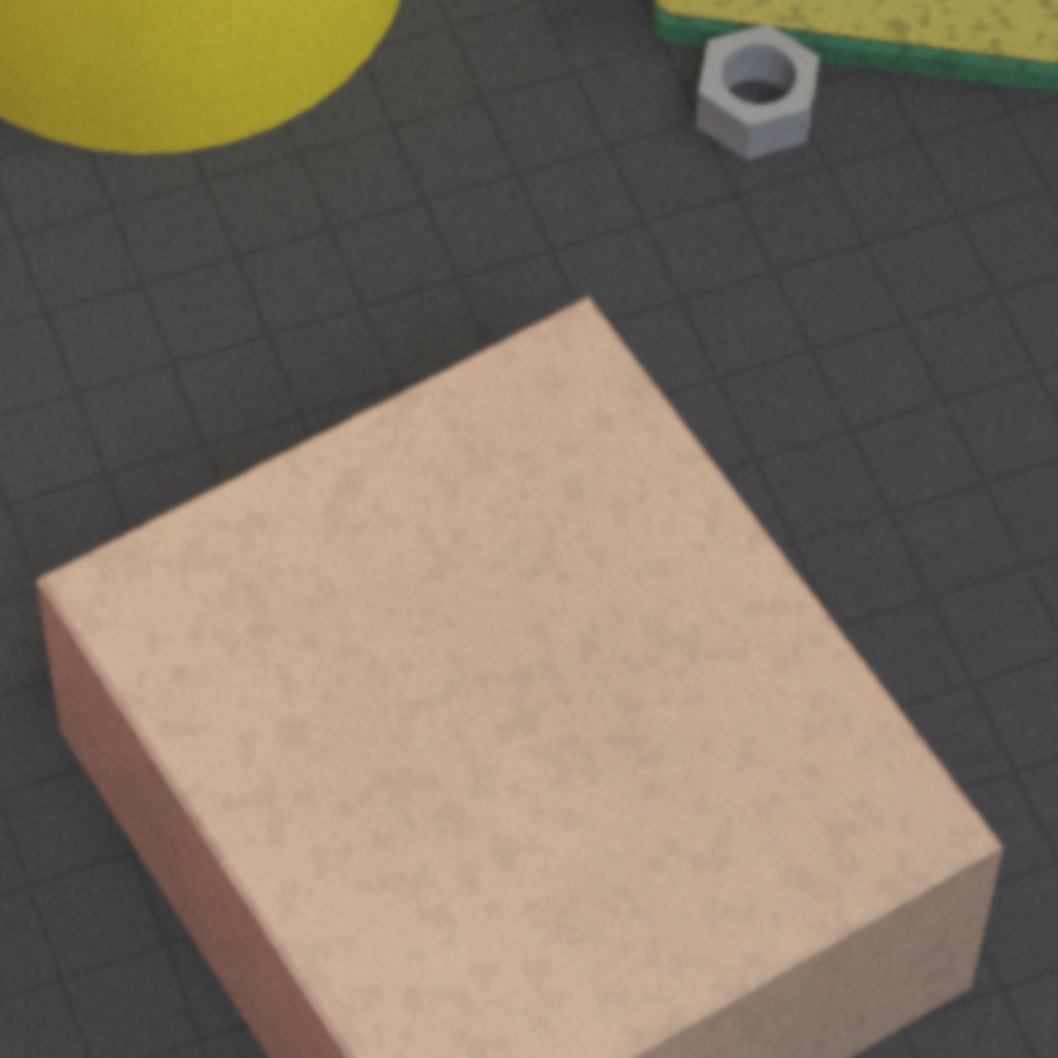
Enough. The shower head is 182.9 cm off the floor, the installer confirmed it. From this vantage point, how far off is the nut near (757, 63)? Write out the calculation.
Real span ≈ 1.6 cm
Endpoints: (701, 82), (812, 100)
Span in pixels = sqrt((812 - 701)^2 + (100 - 82)^2) = 112 px
Focal length ≈ 4430 px
Depth = focal length * real span / span in pixels = 4430 * 1.6 / 112 = 63.3 cm
